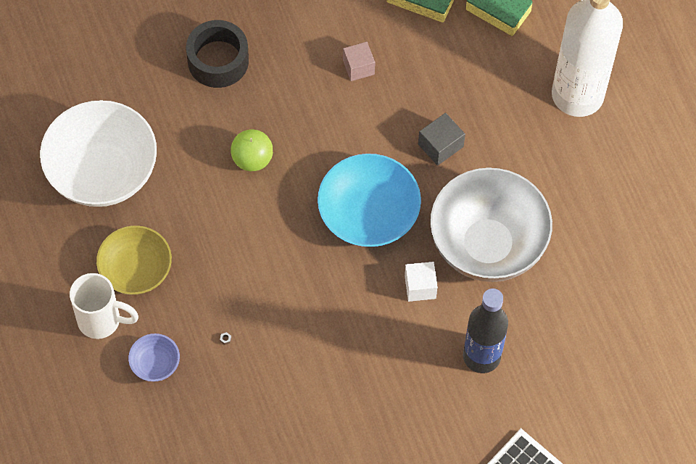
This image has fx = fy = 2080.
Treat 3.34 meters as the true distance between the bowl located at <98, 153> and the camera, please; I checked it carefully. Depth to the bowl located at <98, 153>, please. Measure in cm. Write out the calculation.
Depth = 334.0 cm, as given
No estimate is needed, so the answer is 334.0 cm.
